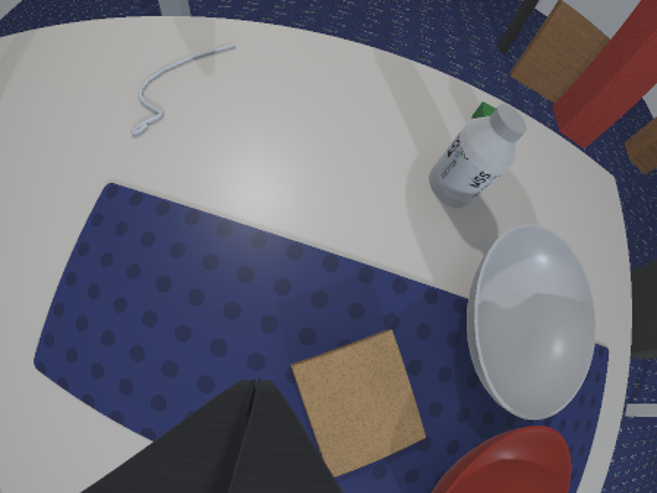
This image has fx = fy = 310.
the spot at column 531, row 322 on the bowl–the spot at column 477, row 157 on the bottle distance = 0.18 m.
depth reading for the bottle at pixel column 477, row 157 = 0.232 m.
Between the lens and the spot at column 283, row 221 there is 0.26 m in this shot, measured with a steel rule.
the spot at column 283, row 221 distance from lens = 0.26 m.
